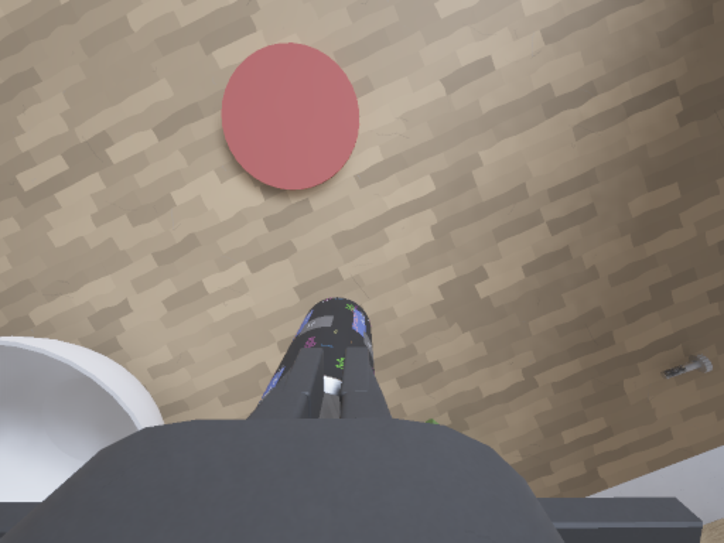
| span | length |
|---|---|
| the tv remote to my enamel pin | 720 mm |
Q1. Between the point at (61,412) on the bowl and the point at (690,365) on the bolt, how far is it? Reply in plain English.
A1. The vector from the point at (690,365) on the bolt to the point at (61,412) on the bowl has a length of 504 mm.

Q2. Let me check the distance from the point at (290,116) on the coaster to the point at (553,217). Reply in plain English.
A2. The segment joining the point at (290,116) on the coaster and the point at (553,217) has a length of 206 mm.

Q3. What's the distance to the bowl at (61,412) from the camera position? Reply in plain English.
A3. The distance between the lens and the bowl at (61,412) is 272 mm.

